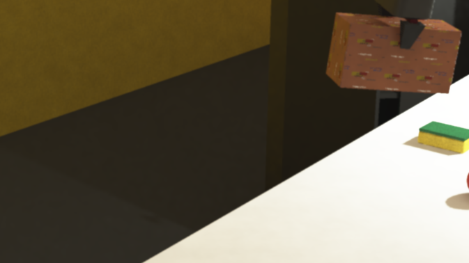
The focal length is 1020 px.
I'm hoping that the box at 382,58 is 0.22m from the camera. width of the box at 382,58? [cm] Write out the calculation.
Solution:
Depth ≈ 154.2 cm
Edge pixels: (391, 90), (396, 16)
Apparent size = sqrt((396 - 391)^2 + (90 - 16)^2) = 74 px
Physical size = depth * apparent size / focal length = 154.2 * 74 / 1020 = 11.2 cm
